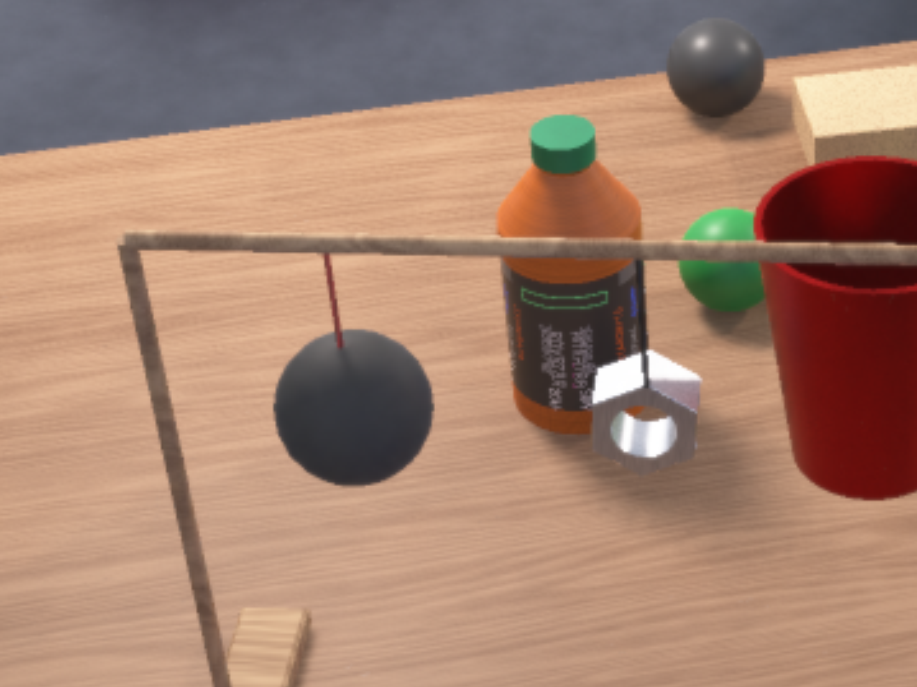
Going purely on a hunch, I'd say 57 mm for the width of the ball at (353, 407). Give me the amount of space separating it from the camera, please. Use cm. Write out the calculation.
Actual span ≈ 5.6 cm
Opposite edges: (283, 443), (422, 373)
Span in the image = √((422 - 283)² + (443 - 373)²) = 156 px
Focal length ≈ 2430 px
Depth = focal length × actual span / span in the image = 2430 × 5.6 / 156 = 87.2 cm
